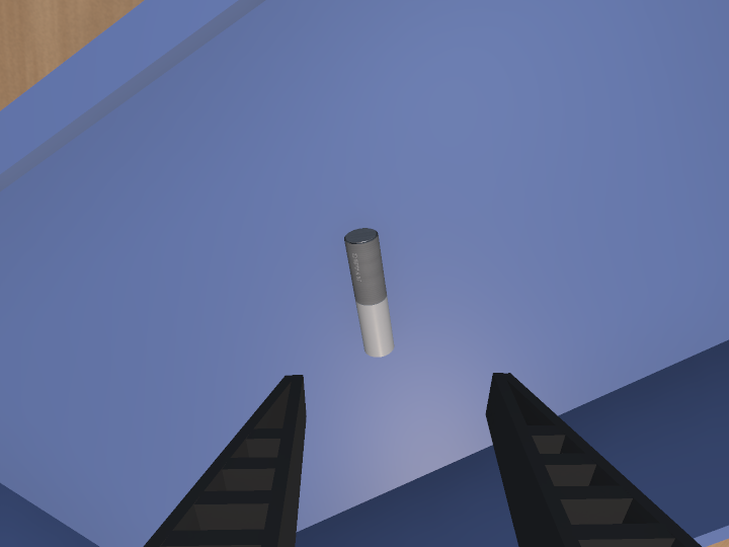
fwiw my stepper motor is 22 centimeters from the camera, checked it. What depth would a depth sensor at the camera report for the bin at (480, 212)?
15.8 centimeters
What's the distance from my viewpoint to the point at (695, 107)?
14.6 centimeters
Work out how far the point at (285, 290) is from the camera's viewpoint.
16.7 centimeters
